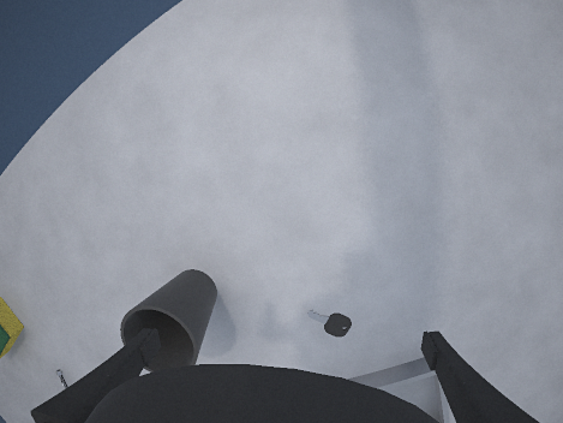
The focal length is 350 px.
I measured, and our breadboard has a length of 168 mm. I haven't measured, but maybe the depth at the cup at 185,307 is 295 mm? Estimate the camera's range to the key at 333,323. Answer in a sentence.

I'd estimate 339 mm.

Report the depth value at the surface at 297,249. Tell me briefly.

329 mm from the camera.

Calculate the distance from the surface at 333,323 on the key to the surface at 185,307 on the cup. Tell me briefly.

~152 mm

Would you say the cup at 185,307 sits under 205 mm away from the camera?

No

